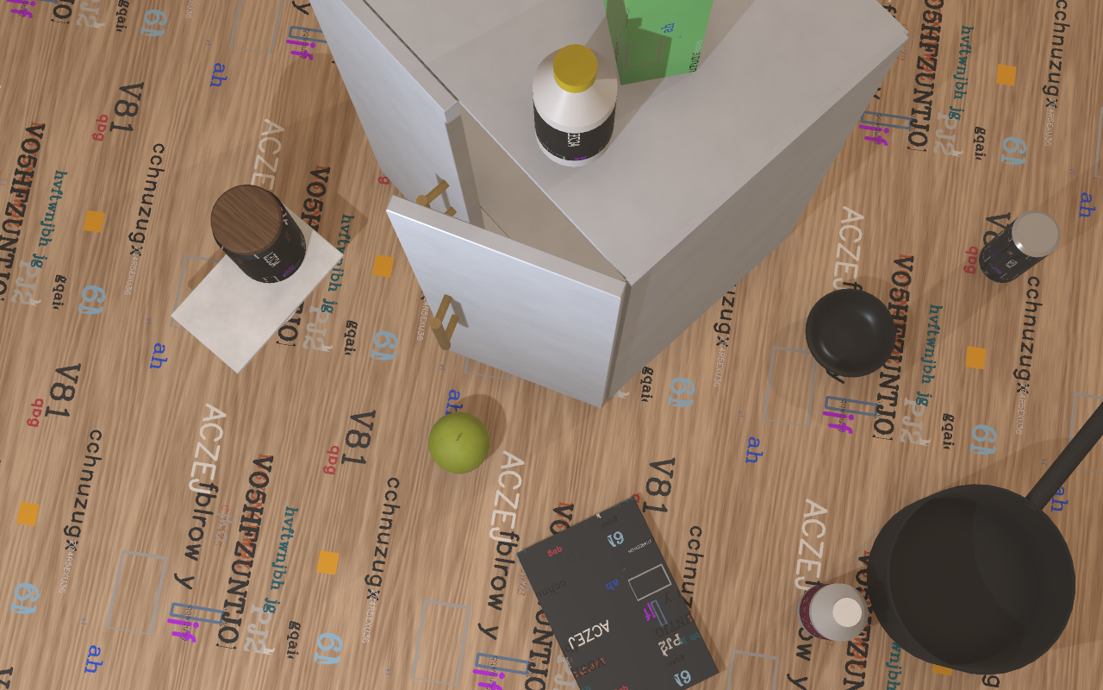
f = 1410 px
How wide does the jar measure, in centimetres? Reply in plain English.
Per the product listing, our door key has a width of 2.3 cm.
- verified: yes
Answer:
In reality, the jar is 7.9 centimetres wide.
